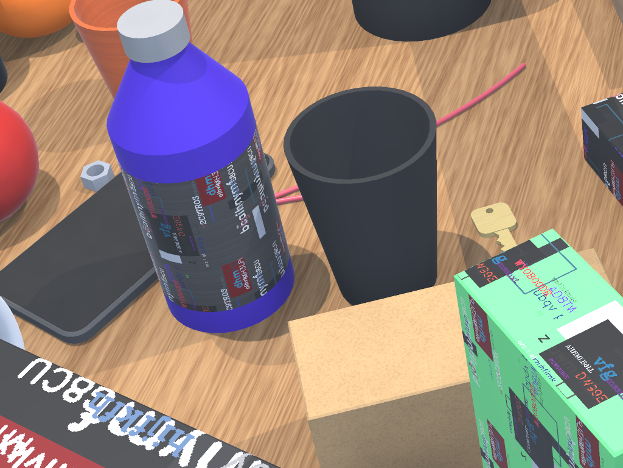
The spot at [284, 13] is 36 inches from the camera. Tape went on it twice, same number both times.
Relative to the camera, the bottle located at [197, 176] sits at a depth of 25.2 inches.
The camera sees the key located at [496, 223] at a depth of 28.5 inches.
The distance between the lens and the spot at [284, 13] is 36 inches.
